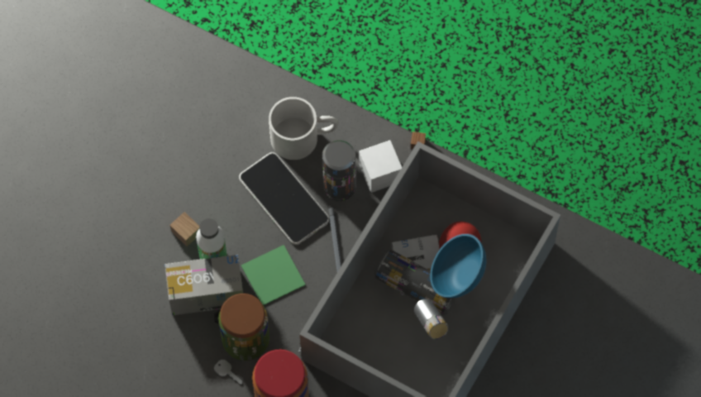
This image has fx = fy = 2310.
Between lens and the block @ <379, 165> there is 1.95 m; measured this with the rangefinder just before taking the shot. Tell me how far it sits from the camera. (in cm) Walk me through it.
Distance from the camera = 195.0 cm (given)
No estimate is needed, so the answer is 195.0 cm.
